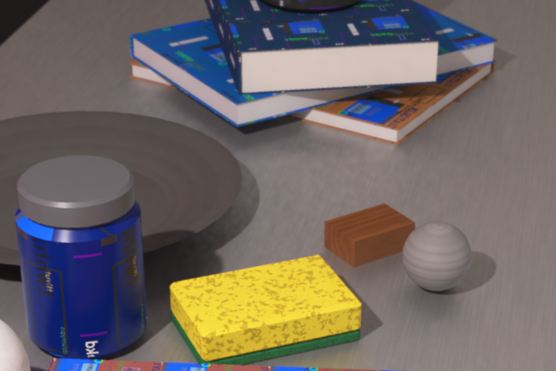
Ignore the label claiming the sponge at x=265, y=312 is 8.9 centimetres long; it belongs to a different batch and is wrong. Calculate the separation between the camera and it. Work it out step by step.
True size ≈ 9.8 cm
Edge pixels: (177, 329), (354, 295)
Apparent size = √((354 − 177)² + (329 − 295)²) = 180 px
Focal length ≈ 1420 px
Depth = focal length × true size / apparent size = 1420 × 9.8 / 180 = 77.3 cm
